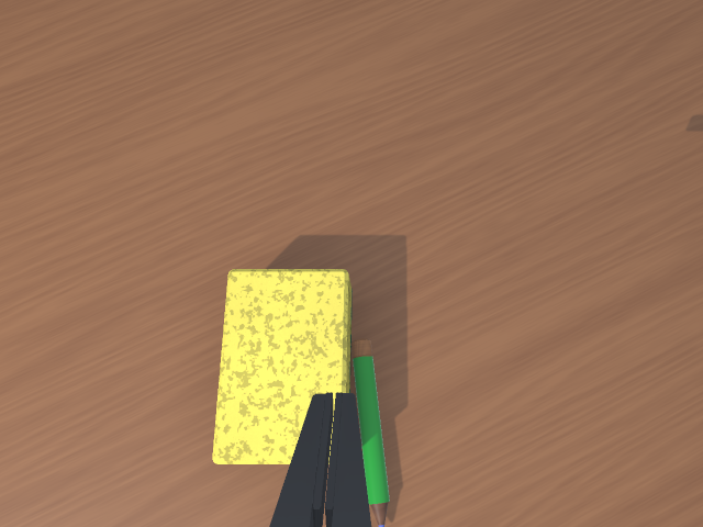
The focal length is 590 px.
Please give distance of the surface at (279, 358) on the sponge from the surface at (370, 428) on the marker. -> 2.4 inches
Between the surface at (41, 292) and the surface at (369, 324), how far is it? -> 7.4 inches
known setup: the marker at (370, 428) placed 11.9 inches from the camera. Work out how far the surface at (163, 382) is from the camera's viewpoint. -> 12.9 inches
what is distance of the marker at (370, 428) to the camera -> 11.9 inches
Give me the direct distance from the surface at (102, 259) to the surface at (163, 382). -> 3.2 inches
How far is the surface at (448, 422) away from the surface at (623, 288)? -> 5 inches
